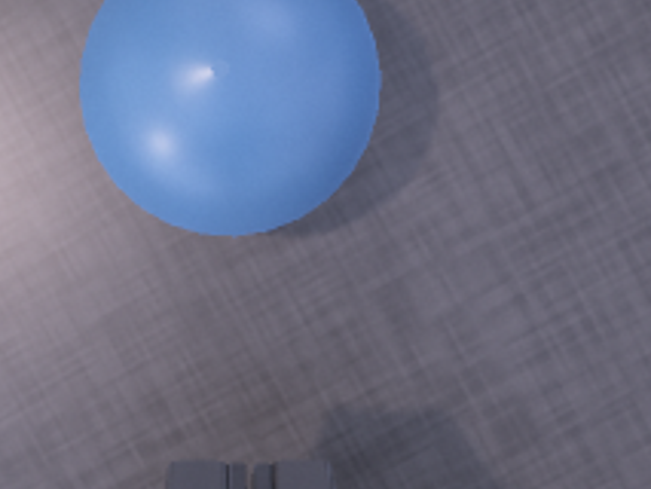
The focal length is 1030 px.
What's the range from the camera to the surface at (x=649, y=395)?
Approximately 175 mm.
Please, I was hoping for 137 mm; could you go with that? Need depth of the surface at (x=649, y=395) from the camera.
Approximately 175 mm.
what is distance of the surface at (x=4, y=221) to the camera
Approximately 169 mm.
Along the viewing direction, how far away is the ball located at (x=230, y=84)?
Approximately 127 mm.
